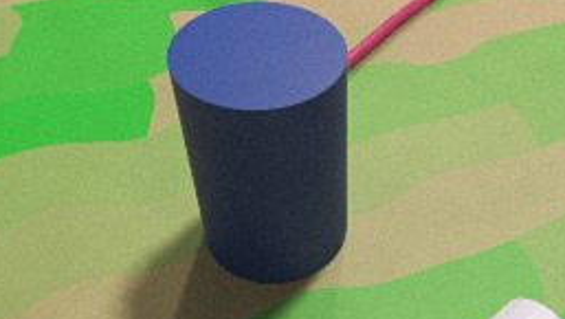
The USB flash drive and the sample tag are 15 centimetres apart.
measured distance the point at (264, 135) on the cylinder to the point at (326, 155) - 1.5 centimetres.
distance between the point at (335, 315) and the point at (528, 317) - 4.2 centimetres.
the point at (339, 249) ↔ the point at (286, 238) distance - 1.9 centimetres.
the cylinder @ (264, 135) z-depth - 13.1 centimetres.
